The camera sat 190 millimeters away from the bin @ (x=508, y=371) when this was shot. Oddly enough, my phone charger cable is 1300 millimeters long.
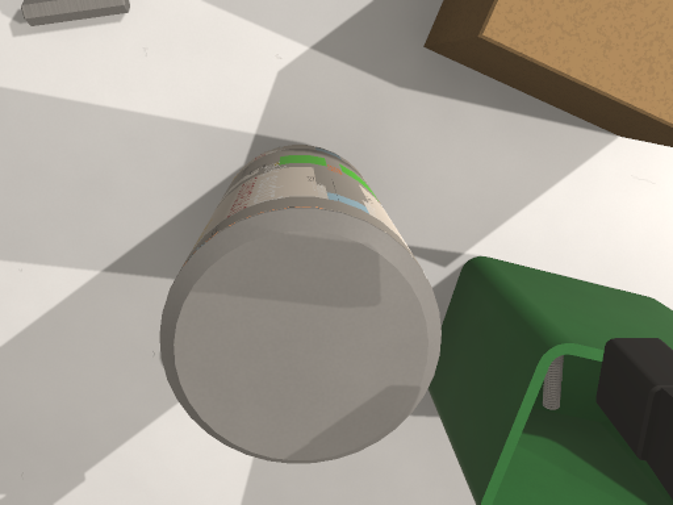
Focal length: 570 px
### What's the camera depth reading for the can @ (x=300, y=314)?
That's 126 millimeters.

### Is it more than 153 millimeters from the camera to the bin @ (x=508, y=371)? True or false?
true

